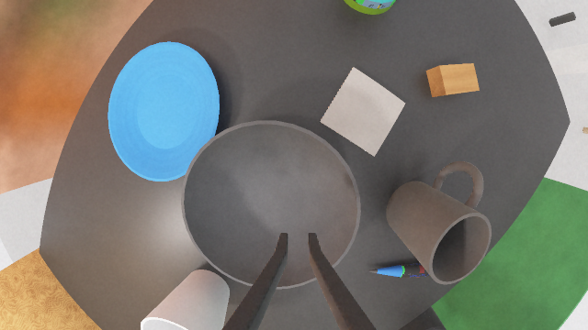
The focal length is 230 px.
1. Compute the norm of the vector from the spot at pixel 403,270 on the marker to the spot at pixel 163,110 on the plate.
13.3 inches.
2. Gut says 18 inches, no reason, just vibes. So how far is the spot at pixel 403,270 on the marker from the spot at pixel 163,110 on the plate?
13.3 inches.
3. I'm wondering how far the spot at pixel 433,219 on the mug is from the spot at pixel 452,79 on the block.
5.7 inches.
